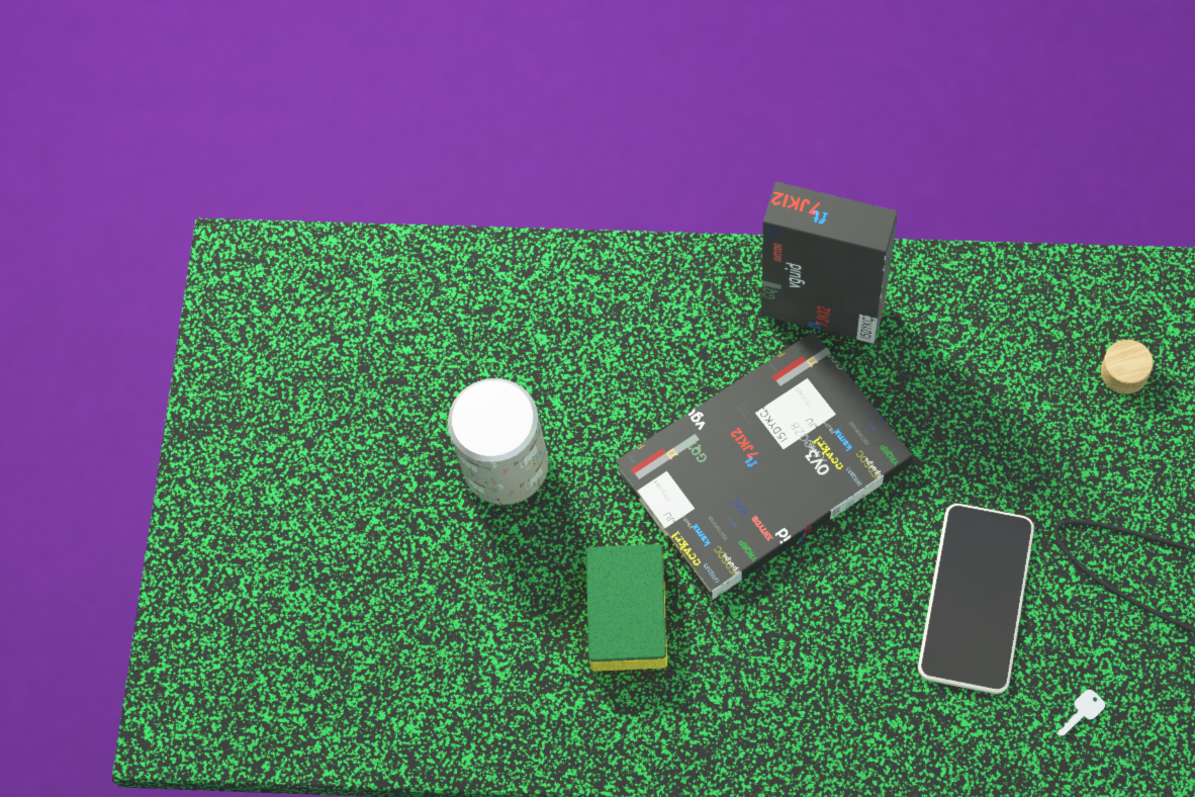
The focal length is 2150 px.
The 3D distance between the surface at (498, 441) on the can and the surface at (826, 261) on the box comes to 31 centimeters.
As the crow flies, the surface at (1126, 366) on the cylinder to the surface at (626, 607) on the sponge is 48 centimeters.
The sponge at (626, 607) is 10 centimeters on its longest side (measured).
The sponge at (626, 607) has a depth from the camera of 172 centimeters.
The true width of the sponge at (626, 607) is 6 centimeters.
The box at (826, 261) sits 173 centimeters from the camera.
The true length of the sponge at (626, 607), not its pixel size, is 10 centimeters.
